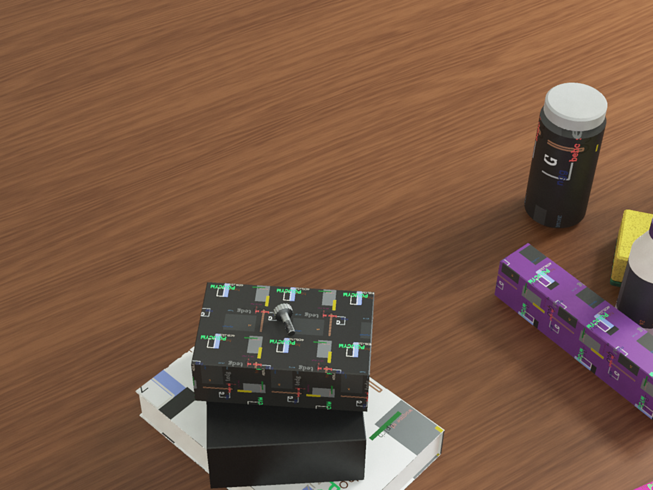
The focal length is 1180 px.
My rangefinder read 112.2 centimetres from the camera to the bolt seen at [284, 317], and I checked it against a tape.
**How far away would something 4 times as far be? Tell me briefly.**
That would be 448.8 centimetres.

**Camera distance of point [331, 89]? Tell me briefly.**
166.3 centimetres.

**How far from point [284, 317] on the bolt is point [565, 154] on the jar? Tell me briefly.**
It comes to 44.2 centimetres.

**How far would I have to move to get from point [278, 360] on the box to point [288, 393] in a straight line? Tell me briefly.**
3.9 centimetres

